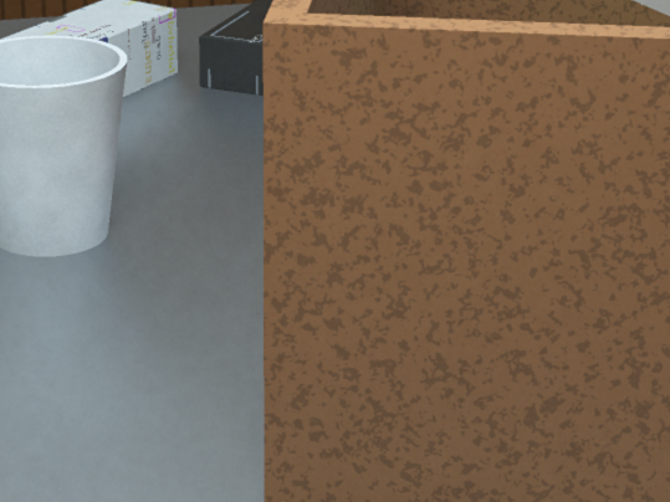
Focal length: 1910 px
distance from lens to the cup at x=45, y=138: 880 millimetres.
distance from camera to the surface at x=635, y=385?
~667 millimetres

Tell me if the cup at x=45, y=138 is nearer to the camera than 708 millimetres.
No

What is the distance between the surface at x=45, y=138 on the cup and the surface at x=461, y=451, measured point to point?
~293 millimetres

